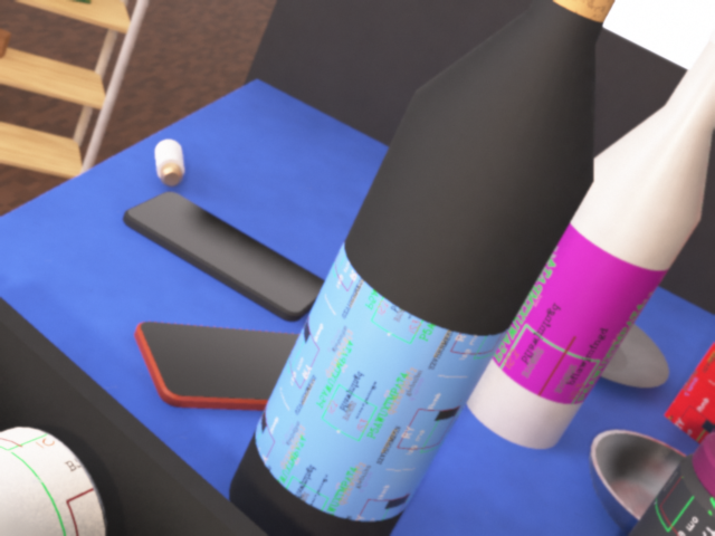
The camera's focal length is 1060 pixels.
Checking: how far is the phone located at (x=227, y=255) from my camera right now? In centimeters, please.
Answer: ~75.3 cm
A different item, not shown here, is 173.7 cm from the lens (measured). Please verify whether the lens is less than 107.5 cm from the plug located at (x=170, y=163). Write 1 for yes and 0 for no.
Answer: 1
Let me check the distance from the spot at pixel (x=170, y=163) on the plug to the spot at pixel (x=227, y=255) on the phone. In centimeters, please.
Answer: ~11 cm
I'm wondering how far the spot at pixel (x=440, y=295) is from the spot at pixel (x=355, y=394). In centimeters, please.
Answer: ~6.5 cm
